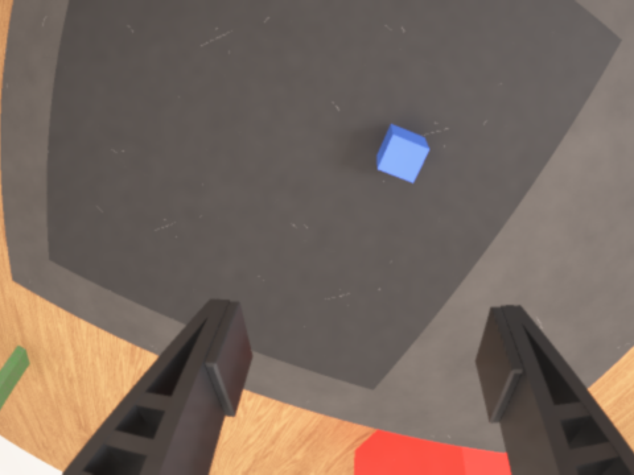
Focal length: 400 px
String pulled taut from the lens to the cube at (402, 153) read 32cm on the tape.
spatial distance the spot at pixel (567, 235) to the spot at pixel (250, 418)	227cm.
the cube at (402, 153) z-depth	32cm.
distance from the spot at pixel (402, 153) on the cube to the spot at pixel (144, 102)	25.4cm.
